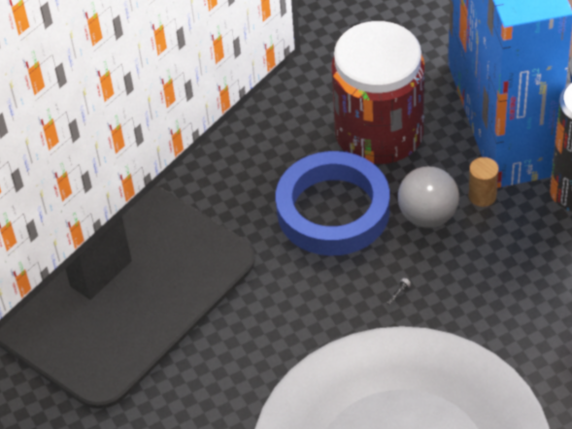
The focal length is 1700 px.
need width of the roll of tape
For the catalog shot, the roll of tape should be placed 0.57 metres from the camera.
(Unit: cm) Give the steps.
Depth ≈ 157.9 cm
Endpoints: (276, 203), (388, 203)
Size in the image = 388 - 276 = 112 px
True size = depth · size in the image / focal length = 157.9 · 112 / 1700 = 10.4 cm
